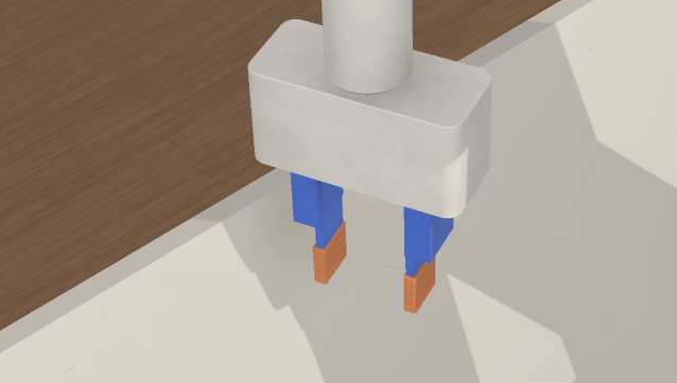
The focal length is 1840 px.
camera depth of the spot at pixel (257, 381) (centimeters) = 103.1
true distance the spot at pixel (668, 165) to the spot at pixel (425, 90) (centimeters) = 34.7
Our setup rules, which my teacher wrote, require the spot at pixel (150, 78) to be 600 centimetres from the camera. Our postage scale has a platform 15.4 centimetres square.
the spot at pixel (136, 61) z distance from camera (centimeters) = 341.2
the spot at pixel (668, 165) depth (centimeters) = 119.2
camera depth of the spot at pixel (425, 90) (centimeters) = 89.3
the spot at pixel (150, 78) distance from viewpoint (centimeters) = 332.5
